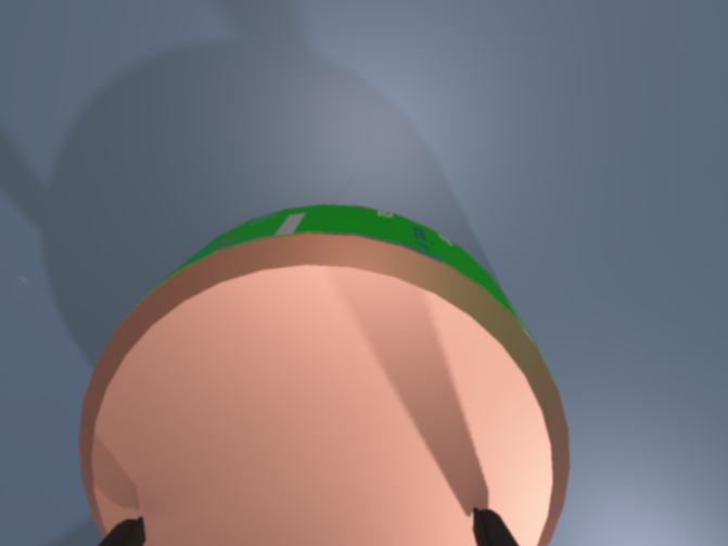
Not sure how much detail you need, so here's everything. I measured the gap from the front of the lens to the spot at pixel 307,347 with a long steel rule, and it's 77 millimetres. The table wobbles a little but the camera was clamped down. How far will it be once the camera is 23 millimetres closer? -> It works out to 54 millimetres.
